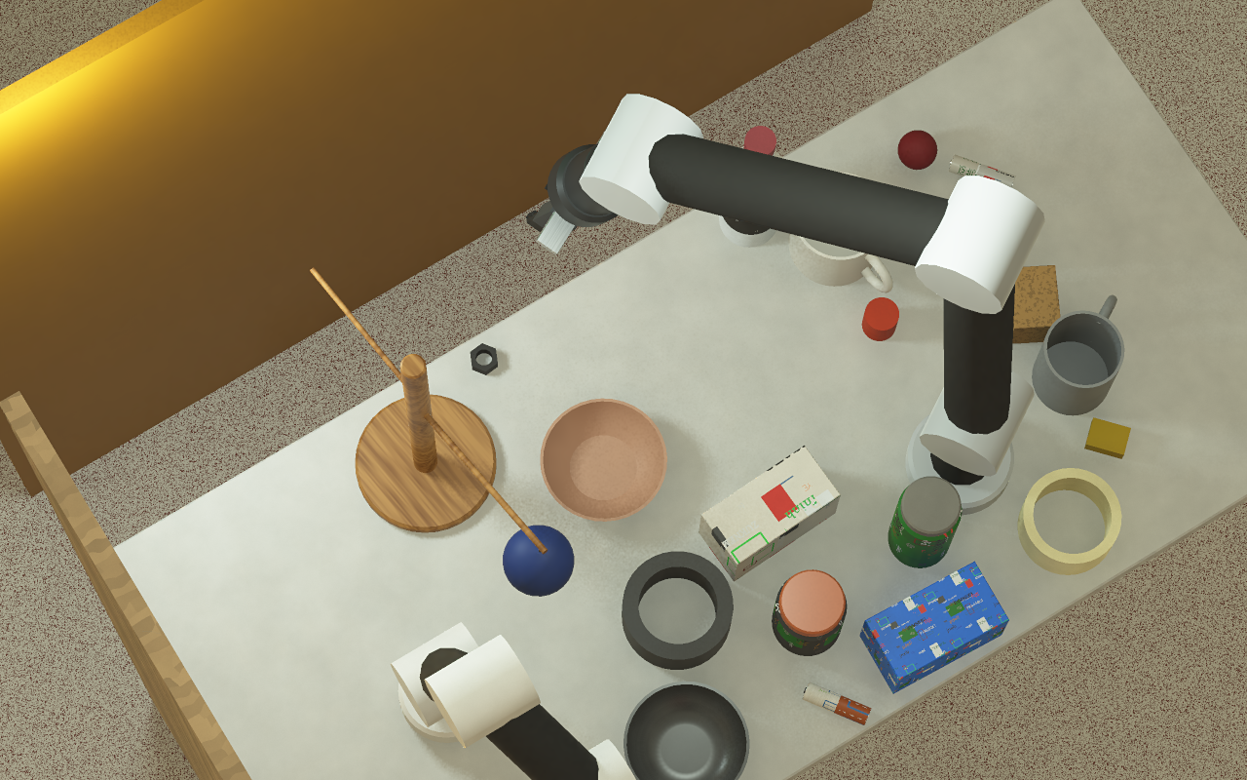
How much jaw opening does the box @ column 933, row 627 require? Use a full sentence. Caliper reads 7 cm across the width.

The physical width of the box @ column 933, row 627 comes out to 7 cm.

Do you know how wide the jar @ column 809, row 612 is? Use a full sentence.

Measured across, the jar @ column 809, row 612 comes to 6 cm.

